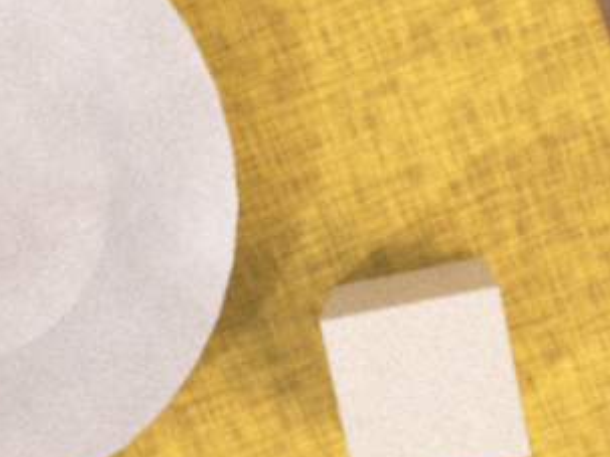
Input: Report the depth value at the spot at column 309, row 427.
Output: 26.5 cm
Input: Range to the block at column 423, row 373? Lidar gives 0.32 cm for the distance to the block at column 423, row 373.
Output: Roughly 21.6 cm. The 0.32 cm figure must have the wrong number or unit.
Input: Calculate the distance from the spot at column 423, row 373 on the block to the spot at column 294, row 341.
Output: 5.4 cm
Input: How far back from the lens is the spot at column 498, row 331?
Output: 21.3 cm
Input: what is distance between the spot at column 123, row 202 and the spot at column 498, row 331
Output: 10.5 cm
